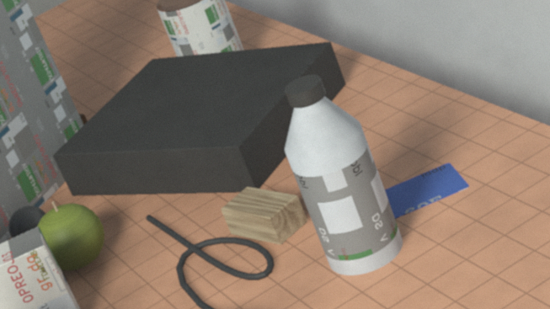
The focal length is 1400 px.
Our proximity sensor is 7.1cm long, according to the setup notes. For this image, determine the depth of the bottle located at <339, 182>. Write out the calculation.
Real size ≈ 17.2 cm
Endpoints: (299, 77), (373, 270)
Size in pixels = √((373 − 299)² + (270 − 77)²) = 207 px
Depth = focal length × real size ÷ size in pixels = 1400 × 17.2 ÷ 207 = 116.3 cm
